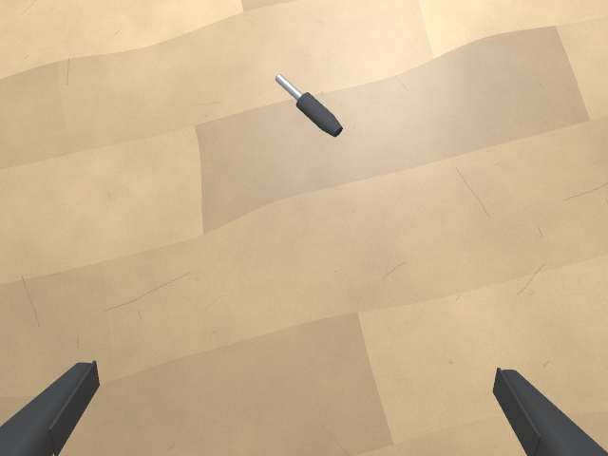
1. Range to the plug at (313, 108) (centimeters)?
22.3
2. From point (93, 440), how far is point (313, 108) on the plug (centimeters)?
17.2
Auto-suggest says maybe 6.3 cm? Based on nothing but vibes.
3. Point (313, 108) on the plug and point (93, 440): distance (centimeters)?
17.2
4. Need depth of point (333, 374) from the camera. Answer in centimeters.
20.1
